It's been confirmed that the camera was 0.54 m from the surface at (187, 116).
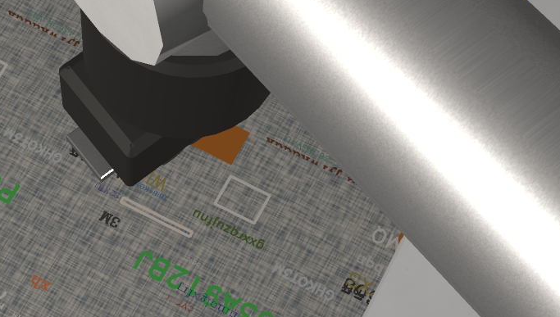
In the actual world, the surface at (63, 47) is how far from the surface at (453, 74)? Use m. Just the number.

1.521

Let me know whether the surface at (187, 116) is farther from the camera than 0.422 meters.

Yes

